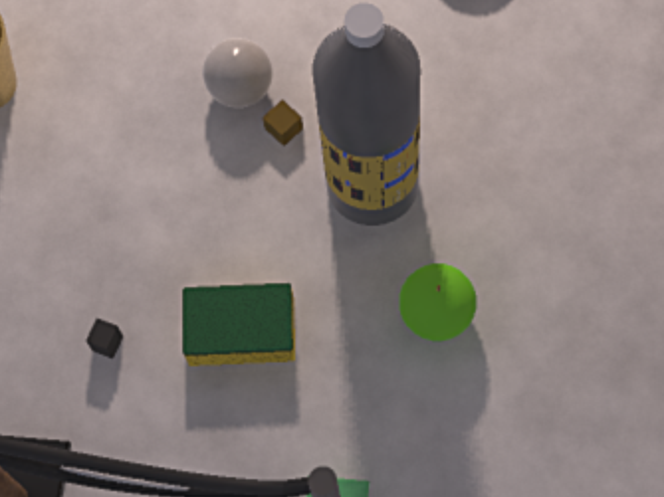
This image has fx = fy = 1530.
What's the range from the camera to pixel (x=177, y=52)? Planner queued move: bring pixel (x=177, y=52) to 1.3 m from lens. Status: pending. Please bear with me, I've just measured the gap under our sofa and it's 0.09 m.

The distance from the camera to pixel (x=177, y=52) is 1.52 m.

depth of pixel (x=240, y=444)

Relative to the camera, pixel (x=240, y=444) sits at a depth of 1.37 m.

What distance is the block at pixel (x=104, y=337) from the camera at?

The distance between the lens and the block at pixel (x=104, y=337) is 1.38 m.

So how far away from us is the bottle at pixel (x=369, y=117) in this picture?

Along the camera's viewing axis, the bottle at pixel (x=369, y=117) is 1.23 m out.

